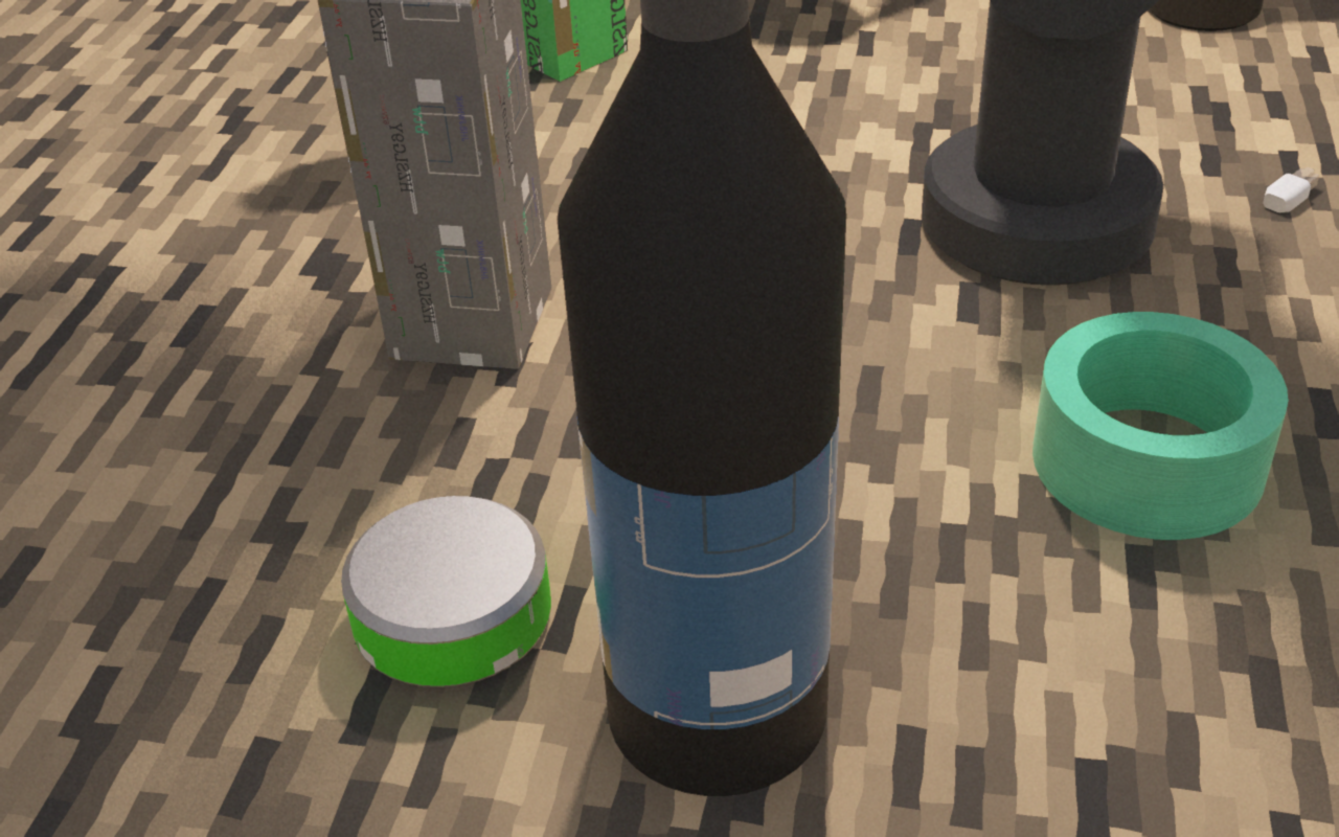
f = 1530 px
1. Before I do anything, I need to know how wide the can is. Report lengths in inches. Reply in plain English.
Maybe 3.2 inches.
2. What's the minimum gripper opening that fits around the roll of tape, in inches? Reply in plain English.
4 inches or so.
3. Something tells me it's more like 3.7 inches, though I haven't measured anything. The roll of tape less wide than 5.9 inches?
yes
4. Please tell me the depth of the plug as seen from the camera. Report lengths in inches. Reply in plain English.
It's 34.1 inches away.
